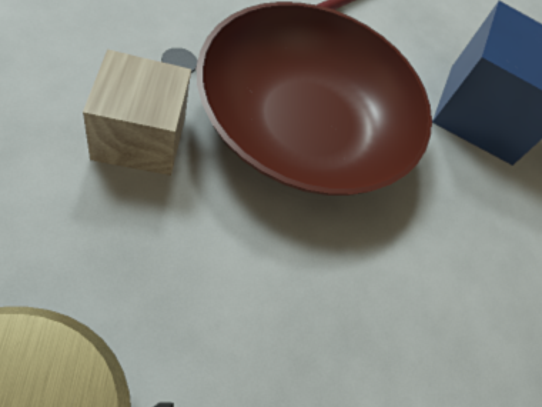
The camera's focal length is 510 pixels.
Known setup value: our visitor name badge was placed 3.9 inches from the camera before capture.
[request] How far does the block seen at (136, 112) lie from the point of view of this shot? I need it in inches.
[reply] It's roughly 9.6 inches from the lens.
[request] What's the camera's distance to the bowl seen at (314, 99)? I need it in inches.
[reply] Around 12.5 inches.
